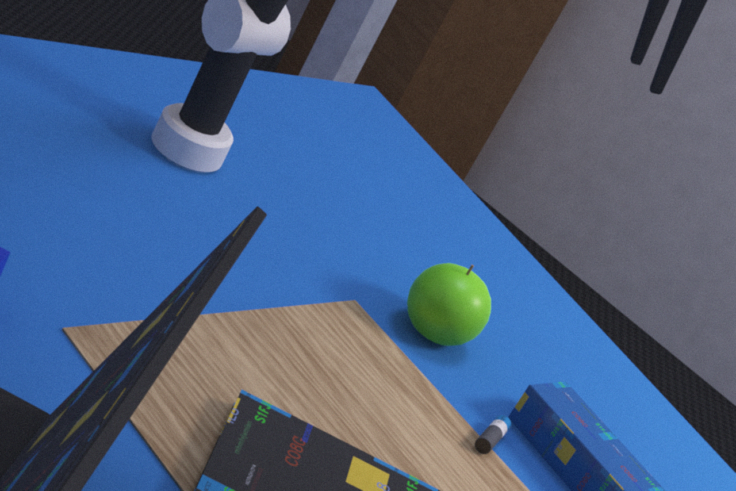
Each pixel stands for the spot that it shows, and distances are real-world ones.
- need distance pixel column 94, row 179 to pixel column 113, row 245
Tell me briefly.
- Estimated: 9.6 centimetres.
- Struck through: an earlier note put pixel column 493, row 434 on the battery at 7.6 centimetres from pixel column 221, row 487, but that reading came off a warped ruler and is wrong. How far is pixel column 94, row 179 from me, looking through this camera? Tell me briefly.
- Roughly 124 centimetres.
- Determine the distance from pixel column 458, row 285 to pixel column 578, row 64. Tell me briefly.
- My estimate is 260.8 centimetres.
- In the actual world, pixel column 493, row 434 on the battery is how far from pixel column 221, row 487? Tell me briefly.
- My estimate is 28.8 centimetres.
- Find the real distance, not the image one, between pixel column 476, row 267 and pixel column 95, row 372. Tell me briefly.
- ~61.7 centimetres
